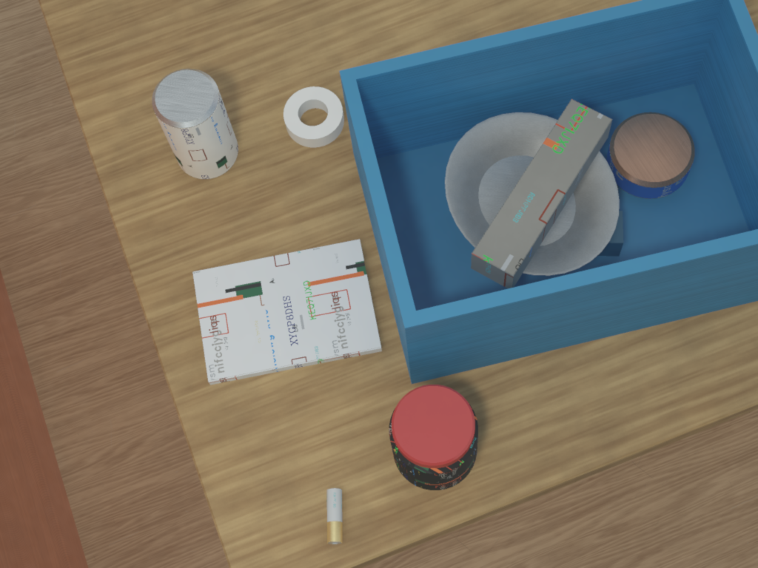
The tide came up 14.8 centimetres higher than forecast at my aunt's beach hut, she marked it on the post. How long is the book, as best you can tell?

17.2 centimetres

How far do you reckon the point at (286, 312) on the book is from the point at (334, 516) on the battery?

21.1 centimetres

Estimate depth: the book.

123.2 centimetres

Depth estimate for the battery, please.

115.3 centimetres

